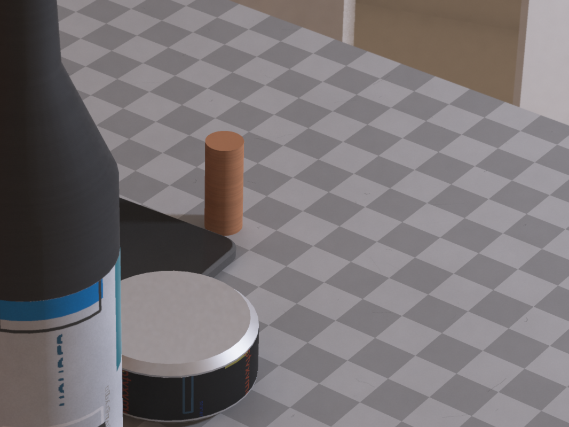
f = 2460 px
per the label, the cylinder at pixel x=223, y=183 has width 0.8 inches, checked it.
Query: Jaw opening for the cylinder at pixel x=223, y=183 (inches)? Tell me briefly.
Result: 0.8 inches
